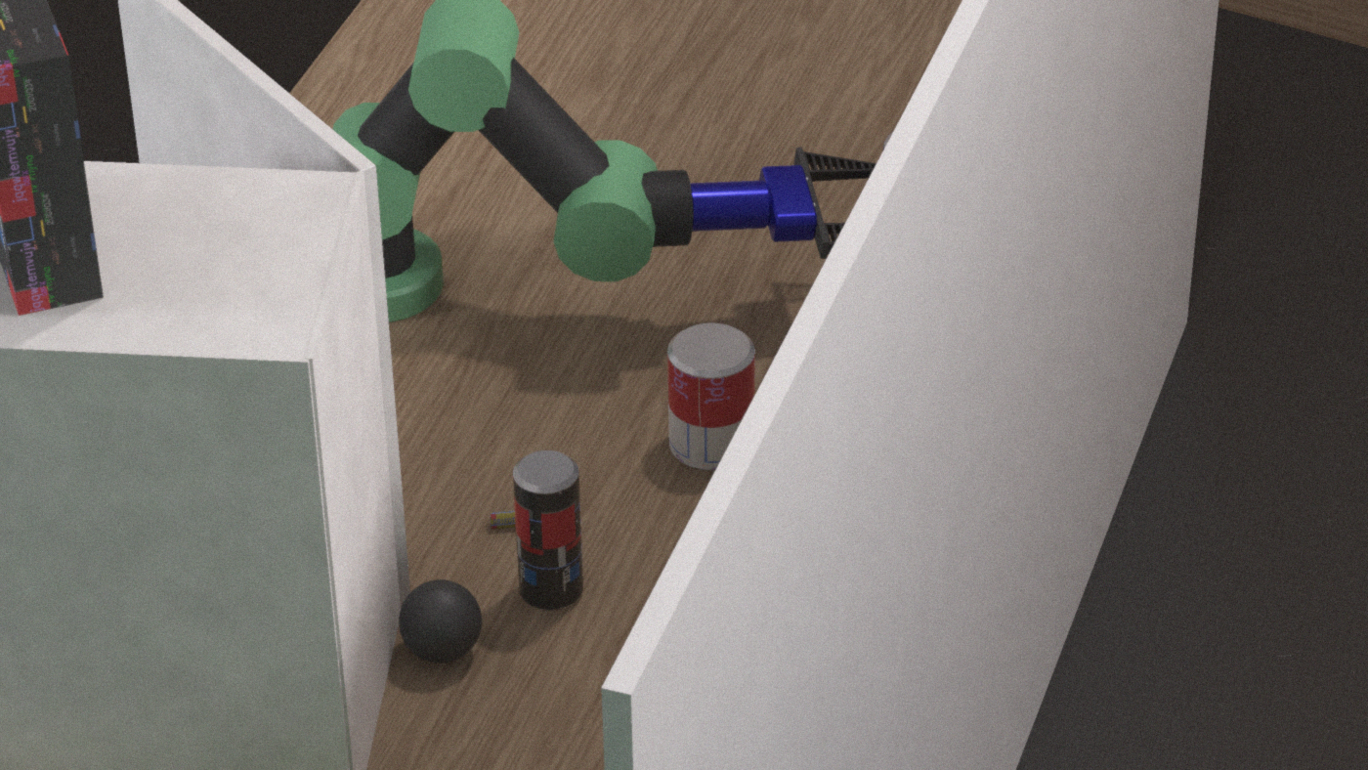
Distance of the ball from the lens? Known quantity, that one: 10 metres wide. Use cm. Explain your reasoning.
10 metres can't be right, so I'll go by the picture.
Real size ≈ 6.5 cm
Opposite edges: (399, 621), (481, 621)
Apparent size = 481 − 399 = 82 px
Focal length ≈ 3490 px
Distance from the camera = focal length × real size ÷ apparent size = 3490 × 6.5 ÷ 82 = 276.6 cm
